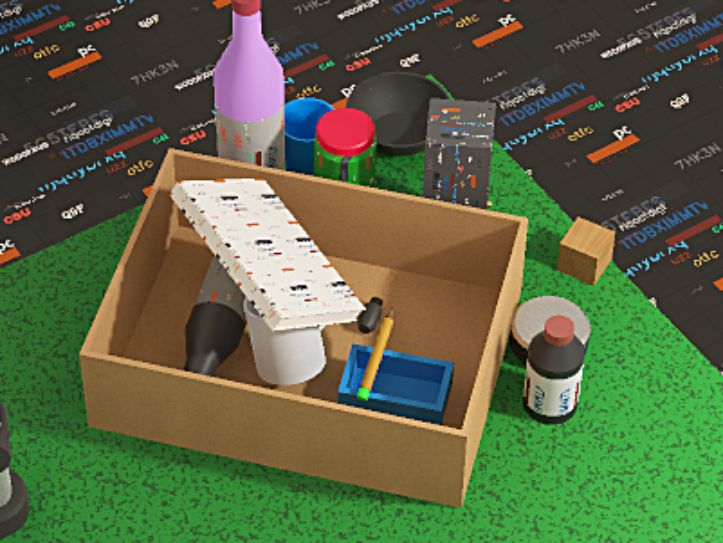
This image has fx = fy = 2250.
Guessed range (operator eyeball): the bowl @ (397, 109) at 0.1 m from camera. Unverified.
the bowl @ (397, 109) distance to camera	2.7 m
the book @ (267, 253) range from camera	2.3 m
